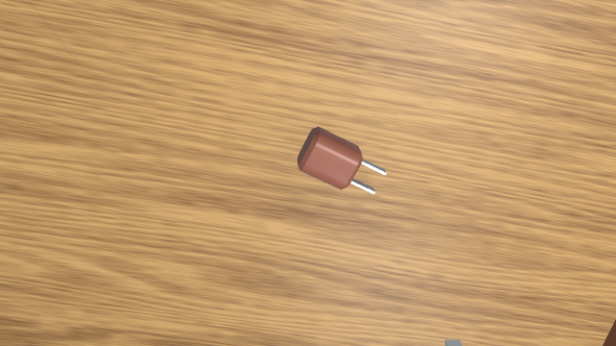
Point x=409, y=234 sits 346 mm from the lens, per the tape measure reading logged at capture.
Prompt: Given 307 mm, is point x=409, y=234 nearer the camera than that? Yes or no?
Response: No.

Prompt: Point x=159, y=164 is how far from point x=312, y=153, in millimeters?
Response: 108 mm.

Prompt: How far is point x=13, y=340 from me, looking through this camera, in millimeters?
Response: 367 mm.

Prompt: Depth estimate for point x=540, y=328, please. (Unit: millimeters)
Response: 380 mm.

